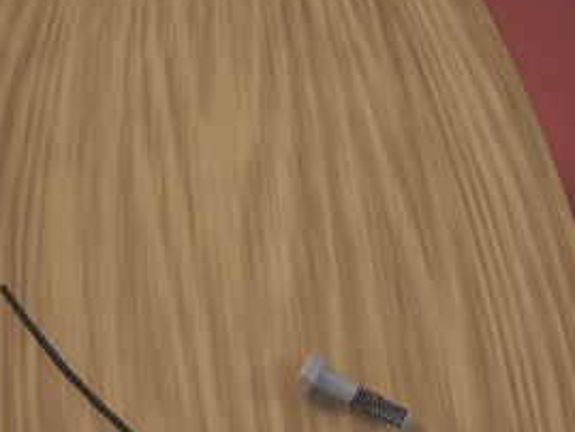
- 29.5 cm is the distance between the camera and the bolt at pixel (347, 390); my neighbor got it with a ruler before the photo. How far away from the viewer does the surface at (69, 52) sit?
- It's 41.6 cm away.
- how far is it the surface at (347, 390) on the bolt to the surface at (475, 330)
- 11.6 cm
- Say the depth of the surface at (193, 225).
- 35.4 cm.
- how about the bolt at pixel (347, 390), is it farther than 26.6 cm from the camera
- Yes.
